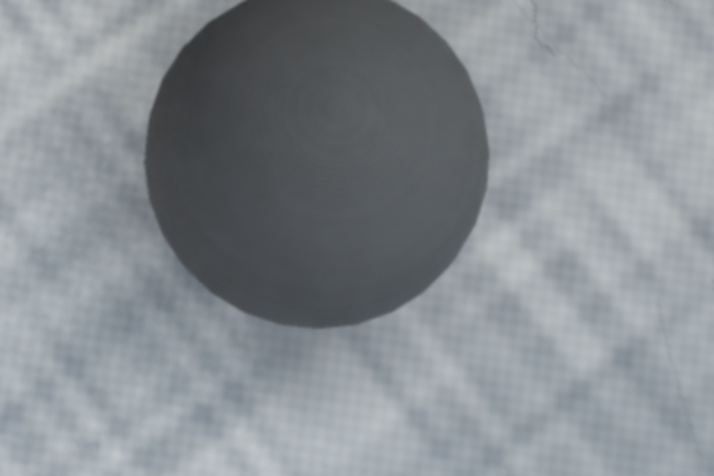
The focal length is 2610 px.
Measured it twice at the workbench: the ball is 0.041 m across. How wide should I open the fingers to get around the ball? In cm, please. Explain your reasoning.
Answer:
Actual size = 4.1 cm, as given
Answer: 4.1 cm
